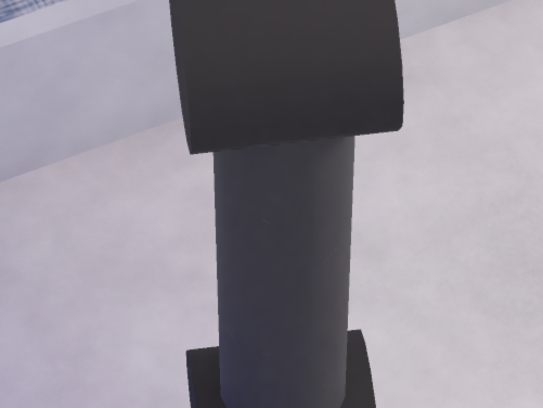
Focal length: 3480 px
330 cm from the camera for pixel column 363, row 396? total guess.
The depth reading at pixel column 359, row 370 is 189 cm.
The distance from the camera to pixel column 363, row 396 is 188 cm.
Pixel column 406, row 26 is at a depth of 228 cm.
